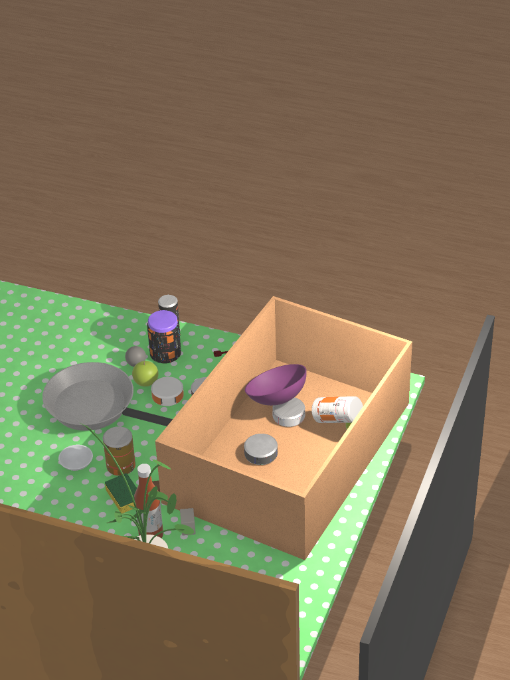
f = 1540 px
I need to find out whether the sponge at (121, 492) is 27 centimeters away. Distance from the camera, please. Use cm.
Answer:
380
